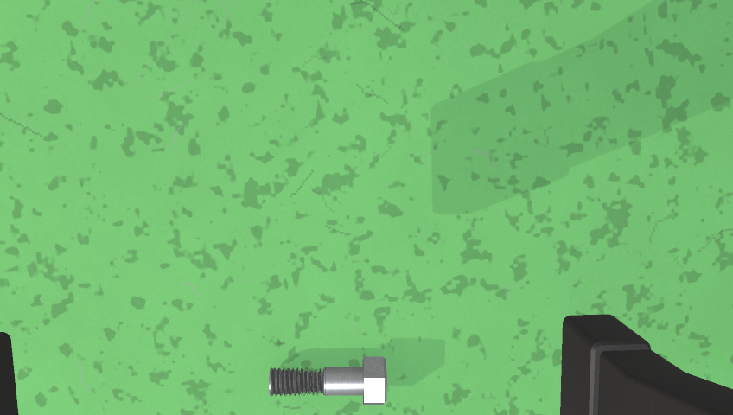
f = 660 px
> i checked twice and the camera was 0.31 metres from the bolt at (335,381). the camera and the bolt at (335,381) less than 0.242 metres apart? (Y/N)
N.
